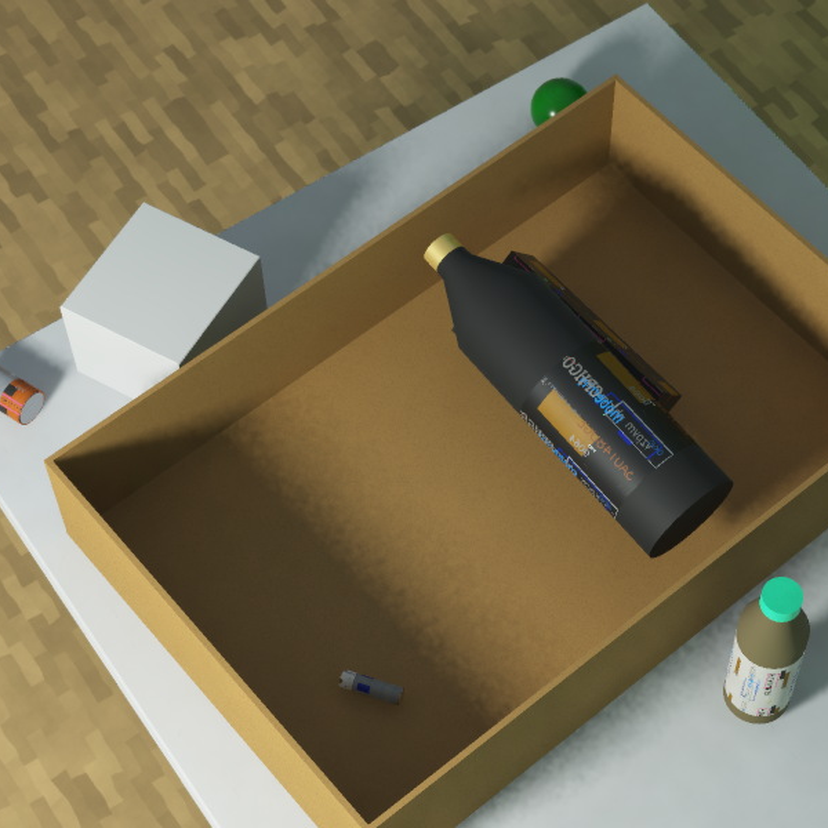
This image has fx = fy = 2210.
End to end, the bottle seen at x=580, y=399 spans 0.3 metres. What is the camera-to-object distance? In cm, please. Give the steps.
Actual size = 30.0 cm (from the question)
Endpoints: (433, 242), (697, 526)
Apparent size = sqrt((697 - 433)**2 + (526 - 242)**2) = 388 px
Distance from the camera = focal length * actual size / apparent size = 2210 * 30.0 / 388 = 170.9 cm
